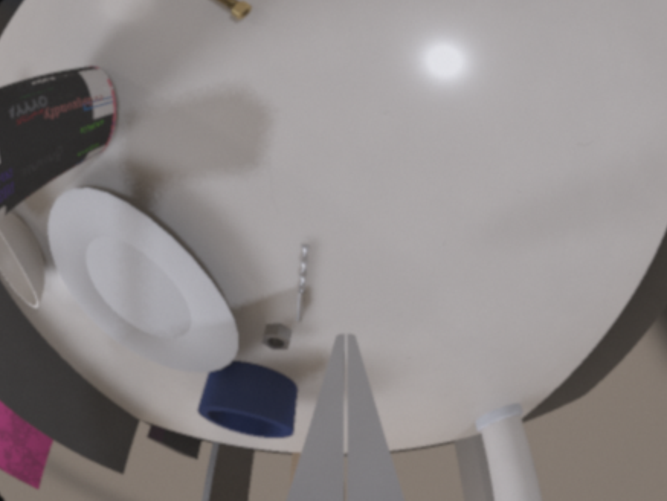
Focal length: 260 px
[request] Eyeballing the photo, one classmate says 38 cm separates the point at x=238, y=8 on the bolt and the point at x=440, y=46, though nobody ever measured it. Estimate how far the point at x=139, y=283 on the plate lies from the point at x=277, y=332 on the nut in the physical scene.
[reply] The 3D distance between the point at x=277, y=332 on the nut and the point at x=139, y=283 on the plate comes to 11.1 cm.
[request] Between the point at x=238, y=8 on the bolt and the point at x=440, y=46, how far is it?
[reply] Measured in 3D, the distance from the point at x=238, y=8 on the bolt to the point at x=440, y=46 is 8.2 cm.
